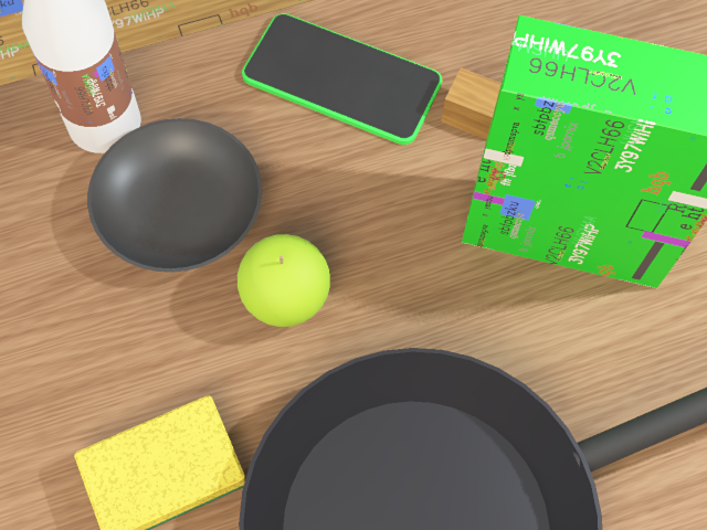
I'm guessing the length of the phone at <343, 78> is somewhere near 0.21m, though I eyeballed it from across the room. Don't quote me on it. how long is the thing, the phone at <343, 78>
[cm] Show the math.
Distance ≈ 86.9 cm
Opposite edges: (257, 44), (428, 111)
Apparent size = √((428 − 257)² + (111 − 44)²) = 184 px
Focal length ≈ 1040 px
True size = distance × apparent size ÷ focal length = 86.9 × 184 ÷ 1040 = 15.4 cm
